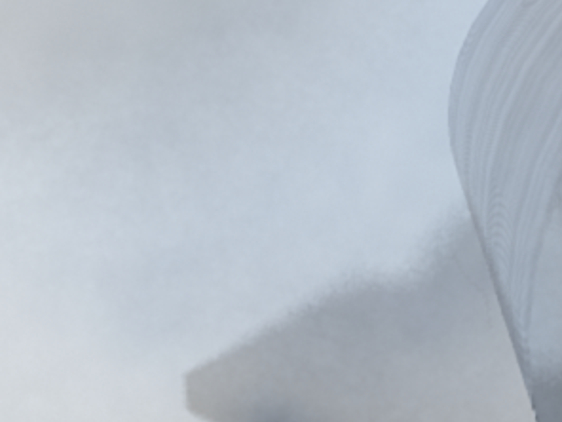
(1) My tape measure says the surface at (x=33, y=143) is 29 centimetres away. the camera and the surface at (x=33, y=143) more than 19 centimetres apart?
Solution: Yes
